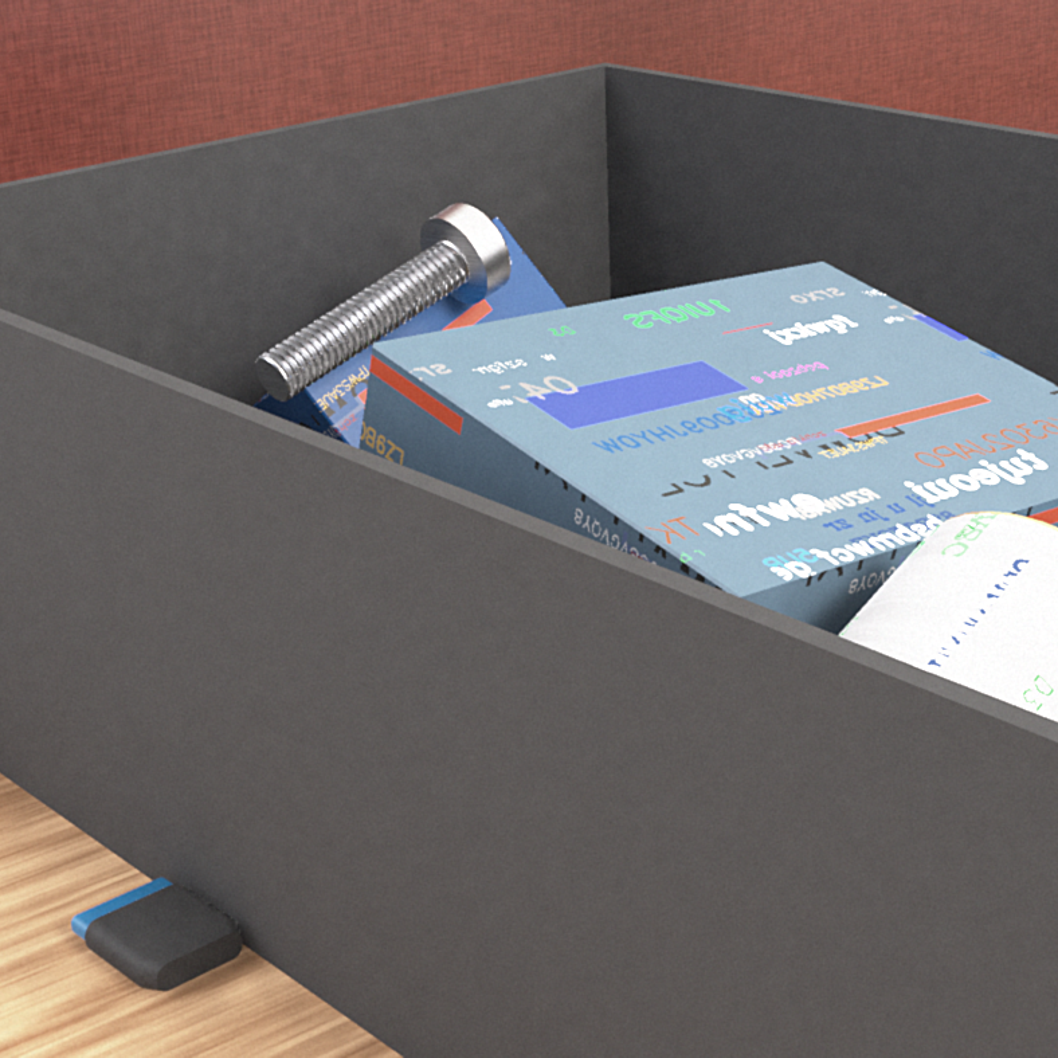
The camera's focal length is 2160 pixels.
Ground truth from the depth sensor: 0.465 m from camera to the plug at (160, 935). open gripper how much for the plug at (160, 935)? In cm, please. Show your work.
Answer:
Distance = 46.5 cm (from the question)
Endpoints: (105, 961), (216, 907)
Size in pixels = sqrt((216 - 105)^2 + (961 - 907)^2) = 123 px
True size = distance * size in pixels / focal length = 46.5 * 123 / 2160 = 2.6 cm
